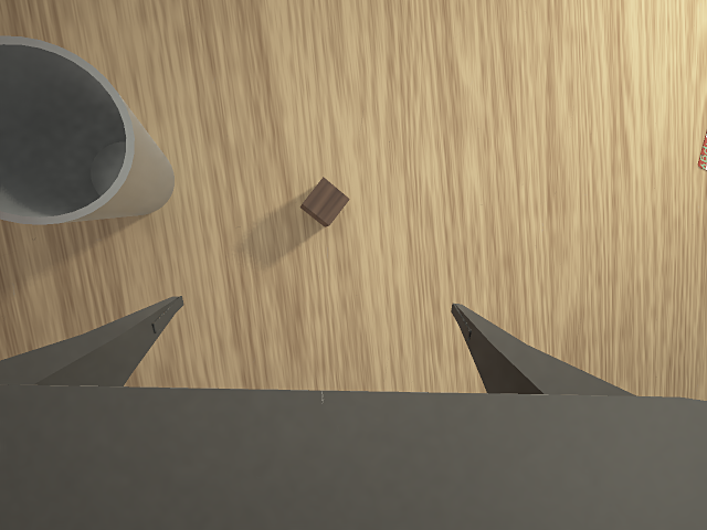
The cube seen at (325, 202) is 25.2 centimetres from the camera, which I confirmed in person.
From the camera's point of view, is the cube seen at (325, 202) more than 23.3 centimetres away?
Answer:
yes
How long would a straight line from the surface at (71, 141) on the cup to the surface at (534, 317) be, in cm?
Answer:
44
